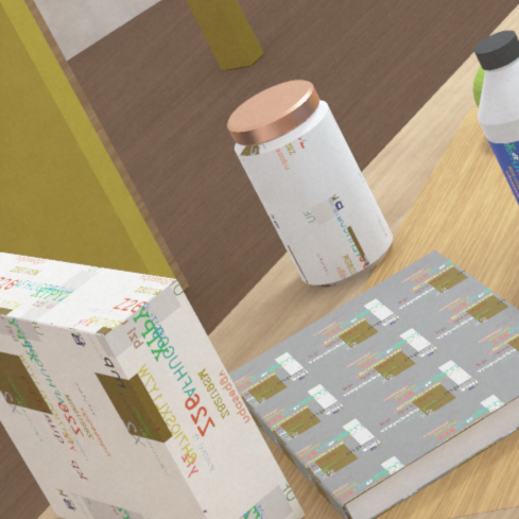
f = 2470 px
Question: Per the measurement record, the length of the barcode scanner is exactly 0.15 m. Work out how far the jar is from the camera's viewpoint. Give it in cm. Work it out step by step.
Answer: Real size ≈ 14.8 cm
Opposite edges: (263, 91), (356, 277)
Size in pixels = sqrt((356 - 263)^2 + (277 - 91)^2) = 208 px
Distance = focal length * real size / size in pixels = 2470 * 14.8 / 208 = 175.8 cm
